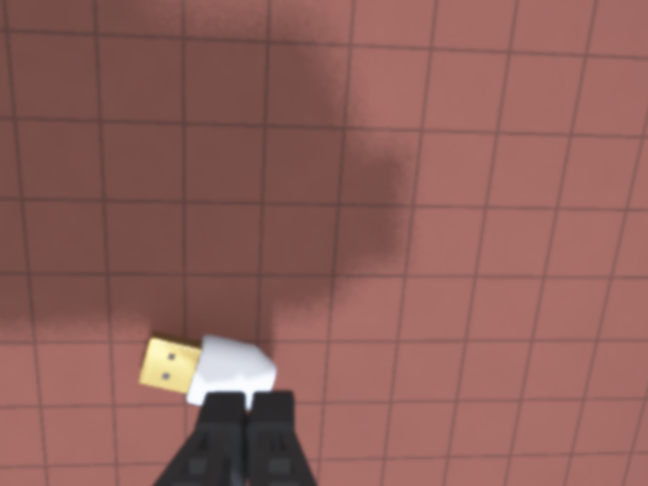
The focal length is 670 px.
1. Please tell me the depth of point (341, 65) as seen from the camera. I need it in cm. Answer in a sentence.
I'd say 14.3 cm.
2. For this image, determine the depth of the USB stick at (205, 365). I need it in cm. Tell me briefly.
15.2 cm or so.
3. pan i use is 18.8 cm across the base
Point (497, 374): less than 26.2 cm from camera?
yes
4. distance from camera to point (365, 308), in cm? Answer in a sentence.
Its depth is about 16.4 cm.
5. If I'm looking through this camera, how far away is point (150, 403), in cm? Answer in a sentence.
The camera is 16.4 cm from point (150, 403).
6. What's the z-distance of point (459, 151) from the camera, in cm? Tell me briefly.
Depth: 15.4 cm.
